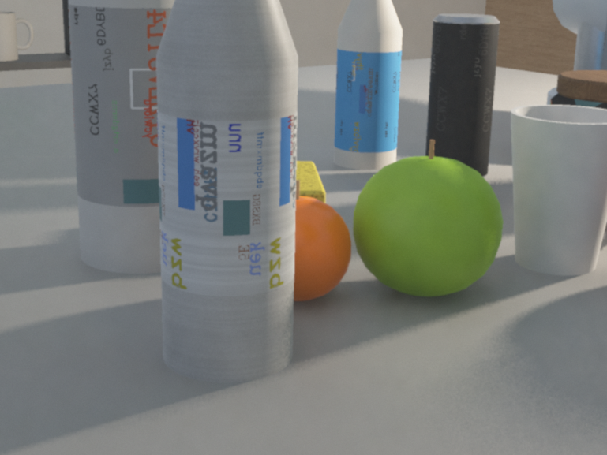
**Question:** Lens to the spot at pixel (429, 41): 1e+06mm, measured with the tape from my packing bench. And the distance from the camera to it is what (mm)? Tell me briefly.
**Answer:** That 1e+06mm doesn't fit this picture. I'd estimate 4459mm.

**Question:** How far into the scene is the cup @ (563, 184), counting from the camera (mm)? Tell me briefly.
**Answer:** Its depth is about 537mm.

